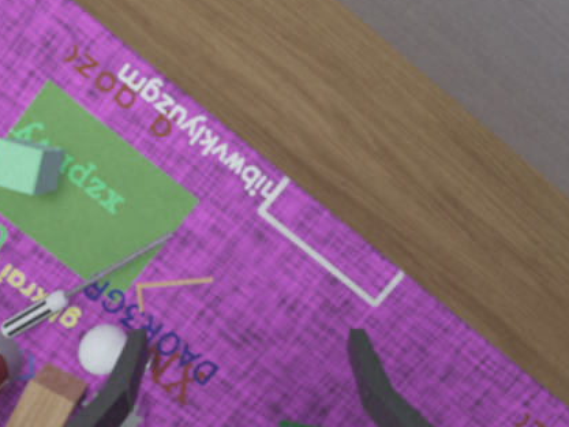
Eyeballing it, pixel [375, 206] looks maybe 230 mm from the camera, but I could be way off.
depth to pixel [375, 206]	880 mm
